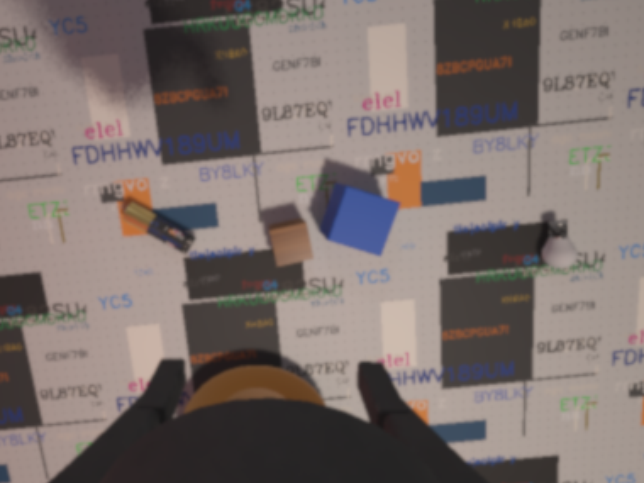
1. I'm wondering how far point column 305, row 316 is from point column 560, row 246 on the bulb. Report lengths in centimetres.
approx. 23.3 centimetres
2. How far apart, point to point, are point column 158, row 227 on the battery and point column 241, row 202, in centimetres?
approx. 7.8 centimetres
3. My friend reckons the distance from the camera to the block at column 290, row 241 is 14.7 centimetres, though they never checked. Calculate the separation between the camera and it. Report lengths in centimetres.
approx. 35 centimetres
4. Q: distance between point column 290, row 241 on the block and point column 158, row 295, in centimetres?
approx. 14 centimetres
